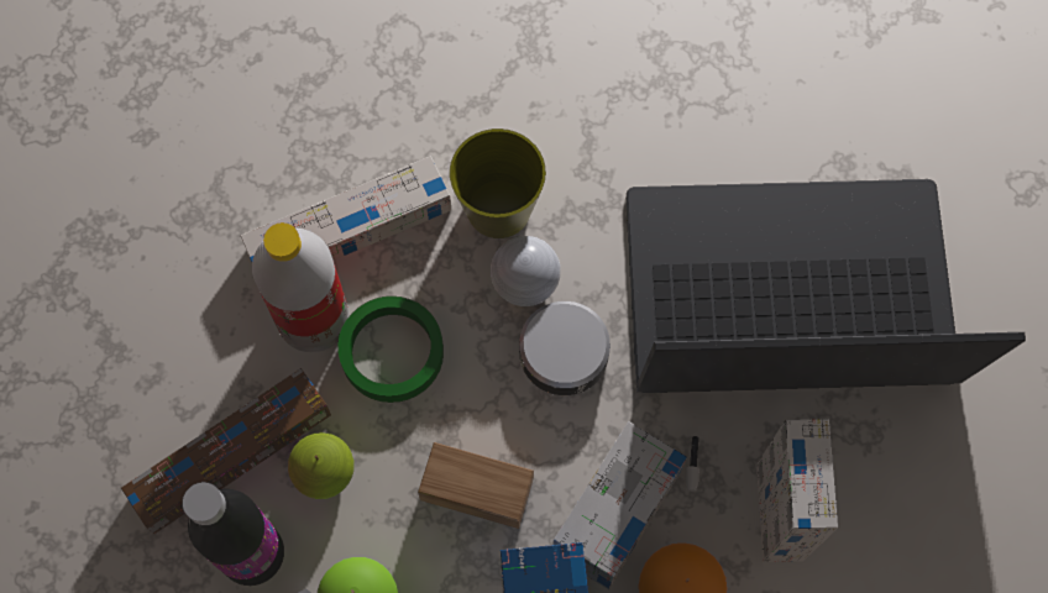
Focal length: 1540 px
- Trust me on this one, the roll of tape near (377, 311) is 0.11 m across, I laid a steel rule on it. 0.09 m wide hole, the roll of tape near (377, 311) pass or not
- Nope.
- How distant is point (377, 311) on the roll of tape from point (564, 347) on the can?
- 0.2 m.
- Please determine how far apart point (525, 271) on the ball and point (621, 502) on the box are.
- 0.26 m.
